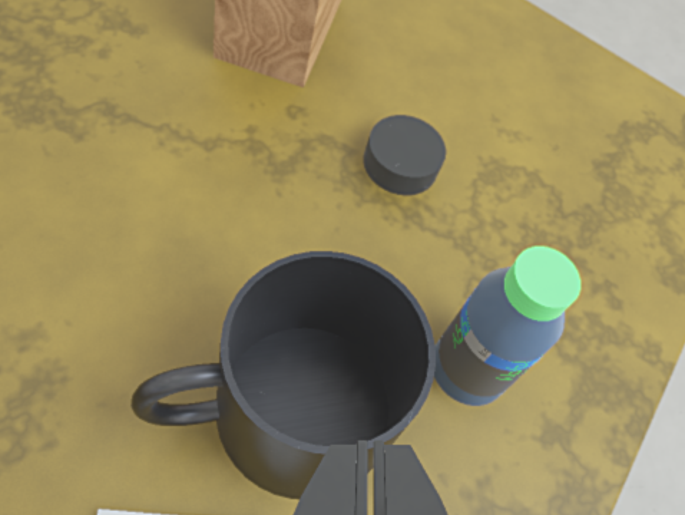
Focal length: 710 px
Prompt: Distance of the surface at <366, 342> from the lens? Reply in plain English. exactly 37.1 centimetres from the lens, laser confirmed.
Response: Depth: 37.1 centimetres.

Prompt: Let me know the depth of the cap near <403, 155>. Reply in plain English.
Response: It's 43.4 centimetres away.

